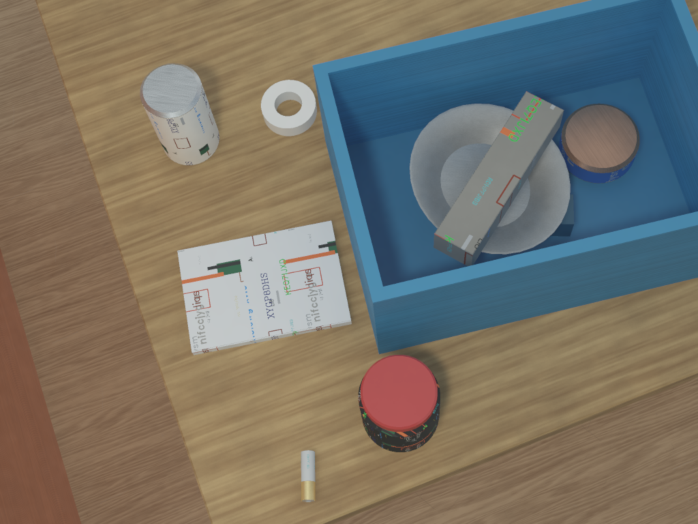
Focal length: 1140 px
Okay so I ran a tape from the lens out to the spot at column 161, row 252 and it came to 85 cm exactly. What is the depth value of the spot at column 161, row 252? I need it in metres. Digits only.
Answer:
0.85
